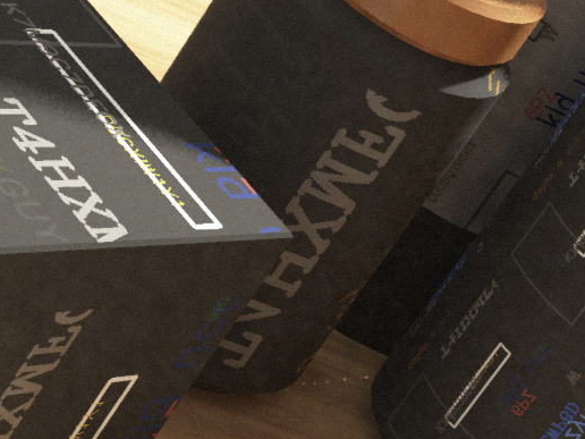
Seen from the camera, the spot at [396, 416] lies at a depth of 60.4cm.
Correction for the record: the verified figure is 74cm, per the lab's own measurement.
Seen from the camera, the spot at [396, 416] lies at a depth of 74cm.
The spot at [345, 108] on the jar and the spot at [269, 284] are 5.5cm apart.
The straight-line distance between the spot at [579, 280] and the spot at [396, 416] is 7.3cm.
